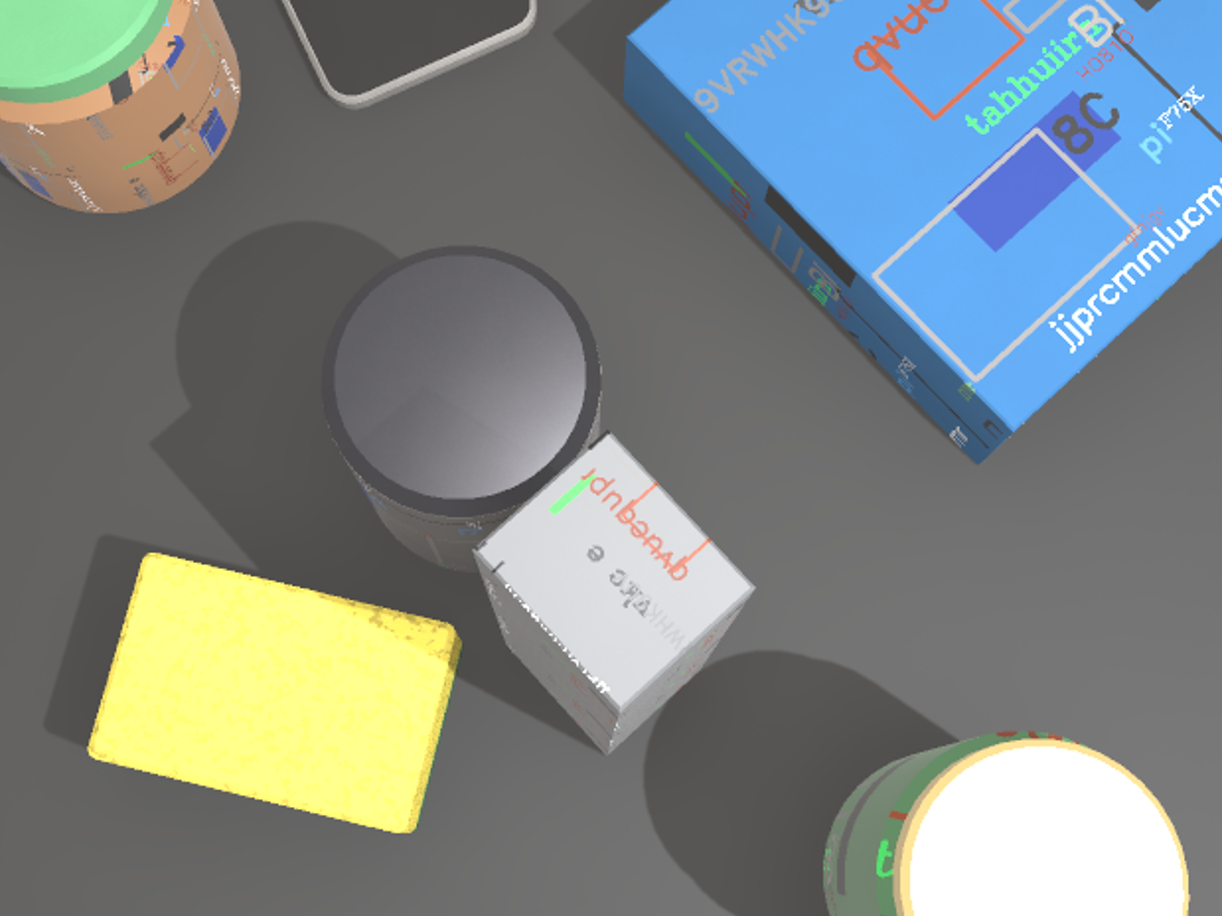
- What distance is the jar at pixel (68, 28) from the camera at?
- Around 52.1 centimetres.
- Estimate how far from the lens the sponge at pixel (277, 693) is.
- Around 54.6 centimetres.
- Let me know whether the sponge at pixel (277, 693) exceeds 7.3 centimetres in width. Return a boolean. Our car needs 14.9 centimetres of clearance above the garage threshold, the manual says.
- False.
